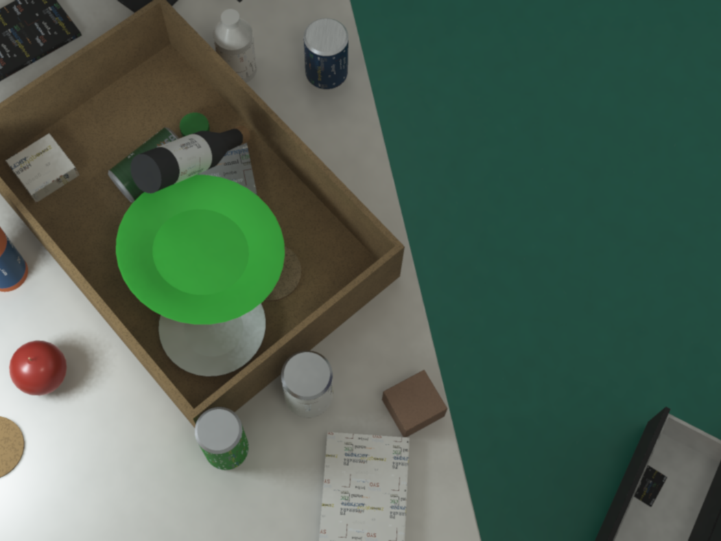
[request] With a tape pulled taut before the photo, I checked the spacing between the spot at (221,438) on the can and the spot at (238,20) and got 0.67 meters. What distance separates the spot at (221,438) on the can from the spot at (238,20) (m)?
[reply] 0.67 meters
